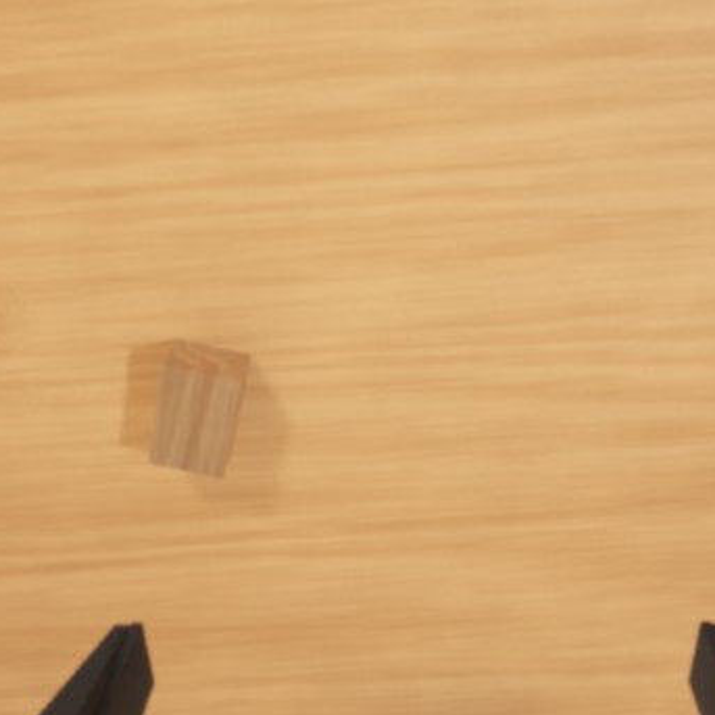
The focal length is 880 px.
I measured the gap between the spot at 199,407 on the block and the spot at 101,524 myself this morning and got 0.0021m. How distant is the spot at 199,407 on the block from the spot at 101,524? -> It looks closer to 0.101m, so I'd double-check that 0.0021m.
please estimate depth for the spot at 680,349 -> It's 0.355m away.
